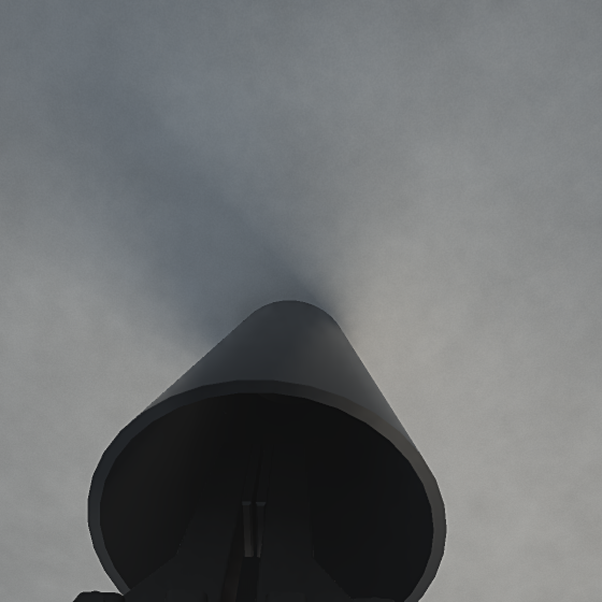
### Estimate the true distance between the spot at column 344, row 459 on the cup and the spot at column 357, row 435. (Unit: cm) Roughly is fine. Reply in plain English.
The distance is about 1 centimeter.

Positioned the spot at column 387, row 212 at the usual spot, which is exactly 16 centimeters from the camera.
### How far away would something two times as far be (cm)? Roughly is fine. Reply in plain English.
It works out to 32 centimeters.

